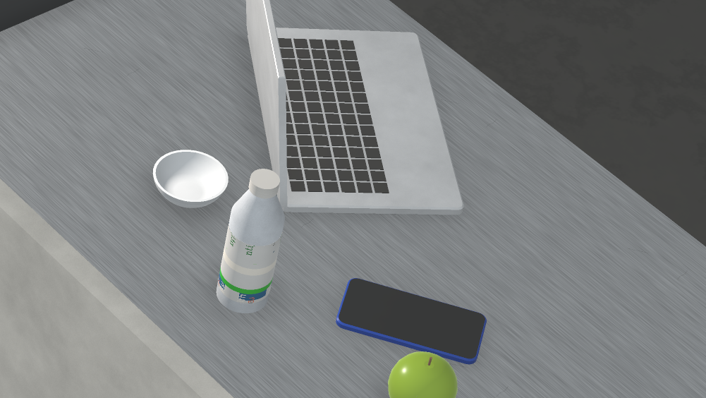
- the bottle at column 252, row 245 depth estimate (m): 2.27
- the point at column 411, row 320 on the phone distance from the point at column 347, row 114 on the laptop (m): 0.32
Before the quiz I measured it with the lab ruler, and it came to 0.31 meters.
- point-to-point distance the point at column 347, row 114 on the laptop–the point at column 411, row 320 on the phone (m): 0.31
